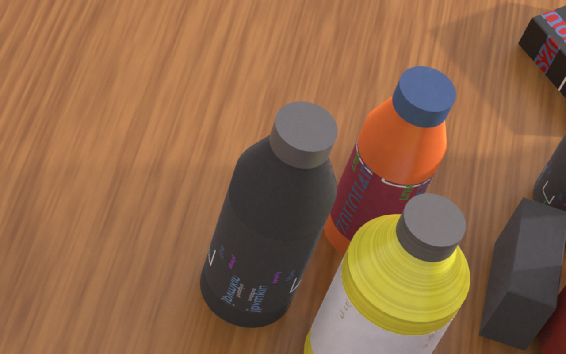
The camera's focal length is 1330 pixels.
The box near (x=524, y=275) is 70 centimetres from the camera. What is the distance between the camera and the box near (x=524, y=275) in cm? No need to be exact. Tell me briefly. Based on your figure, 70 centimetres.
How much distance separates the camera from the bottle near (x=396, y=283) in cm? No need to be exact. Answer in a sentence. The depth is 61 centimetres.
